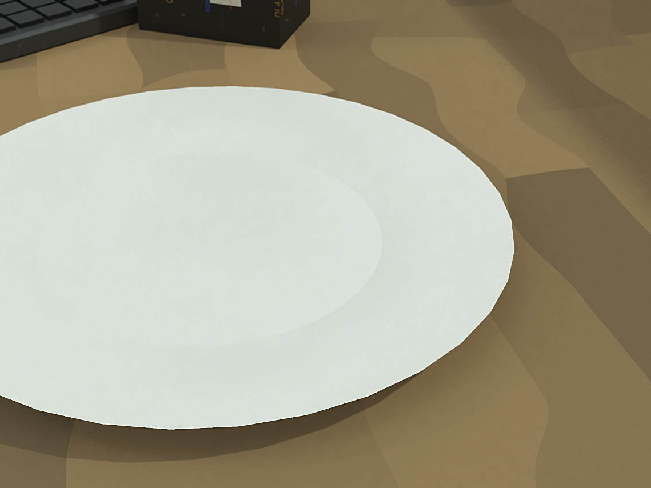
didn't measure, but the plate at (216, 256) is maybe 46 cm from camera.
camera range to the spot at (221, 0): 61 cm
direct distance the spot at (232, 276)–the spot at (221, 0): 25 cm
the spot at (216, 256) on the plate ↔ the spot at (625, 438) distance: 18 cm
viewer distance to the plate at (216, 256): 43 cm
